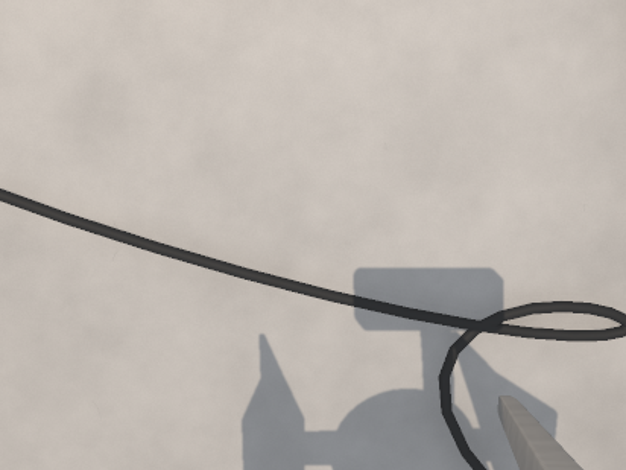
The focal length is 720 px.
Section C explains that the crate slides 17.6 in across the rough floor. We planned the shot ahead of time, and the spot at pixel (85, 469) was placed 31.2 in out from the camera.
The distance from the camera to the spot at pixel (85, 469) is 31.2 in.
